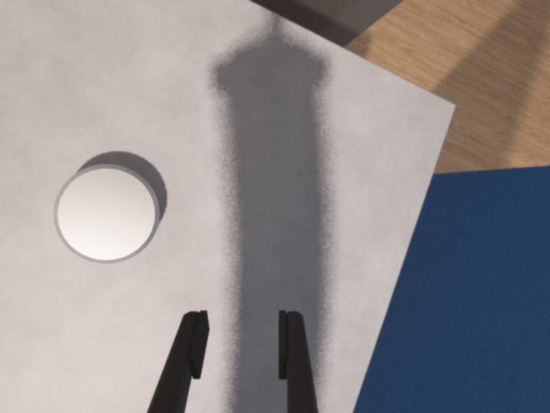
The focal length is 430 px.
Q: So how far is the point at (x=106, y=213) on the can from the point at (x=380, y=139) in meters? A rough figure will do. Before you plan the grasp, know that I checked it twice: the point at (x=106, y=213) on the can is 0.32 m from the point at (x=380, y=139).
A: 0.32 m
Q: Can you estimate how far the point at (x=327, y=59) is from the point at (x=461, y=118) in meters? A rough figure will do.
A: Approximately 1.19 m
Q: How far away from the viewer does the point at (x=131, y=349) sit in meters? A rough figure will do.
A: Approximately 0.46 m
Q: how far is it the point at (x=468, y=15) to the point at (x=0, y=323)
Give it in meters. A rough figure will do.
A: Approximately 1.65 m
